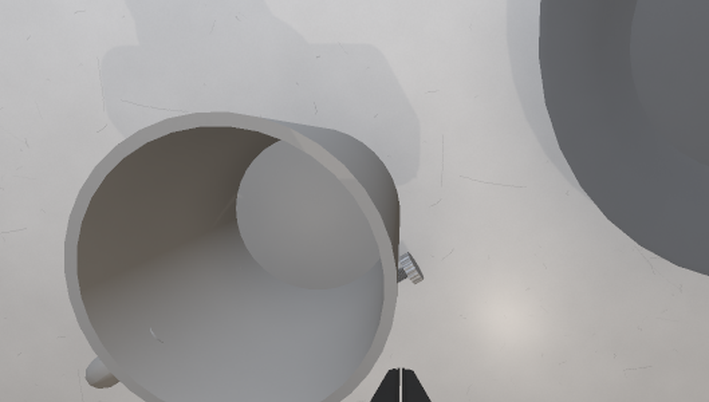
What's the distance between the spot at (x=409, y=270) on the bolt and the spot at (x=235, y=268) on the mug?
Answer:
7.4cm
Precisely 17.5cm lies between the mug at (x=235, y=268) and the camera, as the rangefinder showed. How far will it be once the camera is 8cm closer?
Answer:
9.5cm
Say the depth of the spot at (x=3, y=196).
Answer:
20.9cm
